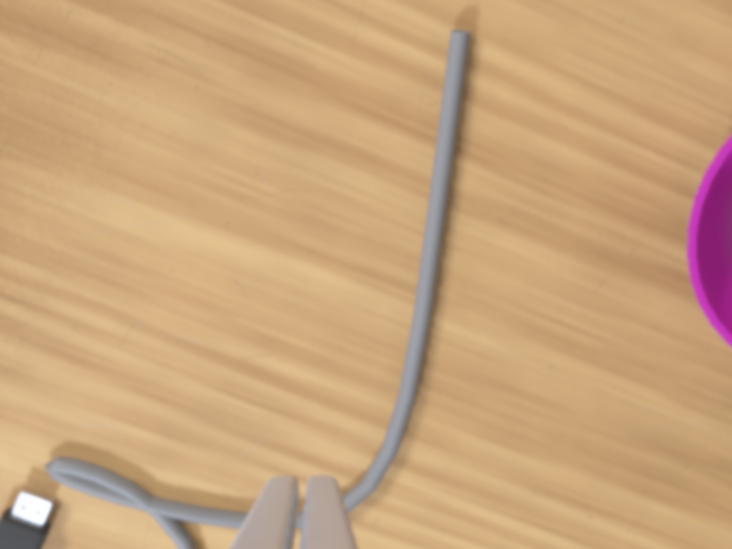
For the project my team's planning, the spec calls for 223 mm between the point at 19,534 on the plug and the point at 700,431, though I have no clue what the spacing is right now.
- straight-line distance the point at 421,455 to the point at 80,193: 158 mm
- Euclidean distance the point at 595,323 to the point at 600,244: 31 mm
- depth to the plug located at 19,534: 416 mm
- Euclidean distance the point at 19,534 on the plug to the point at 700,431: 260 mm
